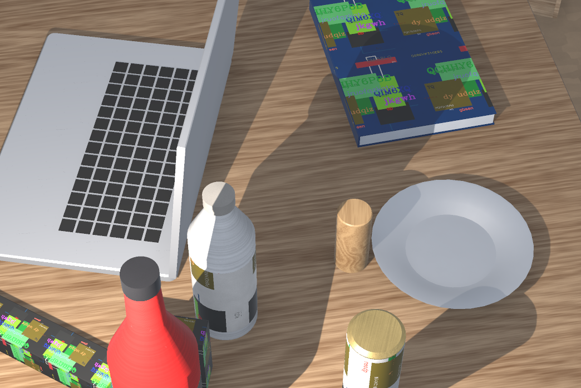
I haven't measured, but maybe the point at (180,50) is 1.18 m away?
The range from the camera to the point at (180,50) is 1.443 m.
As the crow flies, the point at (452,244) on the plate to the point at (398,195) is 0.081 m.
